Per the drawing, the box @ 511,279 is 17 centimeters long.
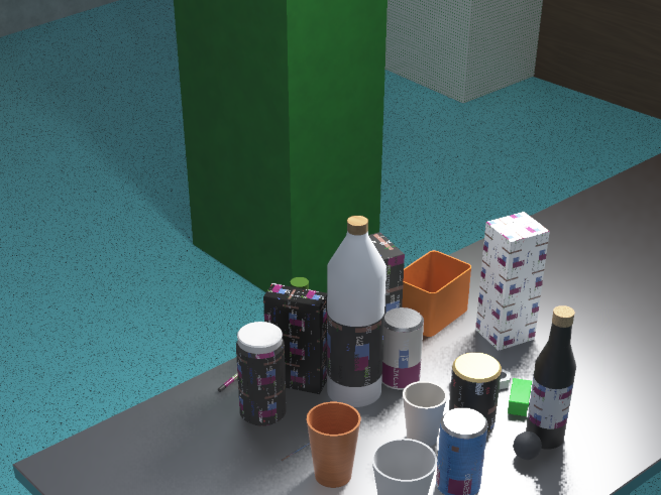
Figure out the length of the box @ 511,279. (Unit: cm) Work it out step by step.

True size = 17.0 cm (your figure)
There's nothing to calculate: the length is 17.0 cm.
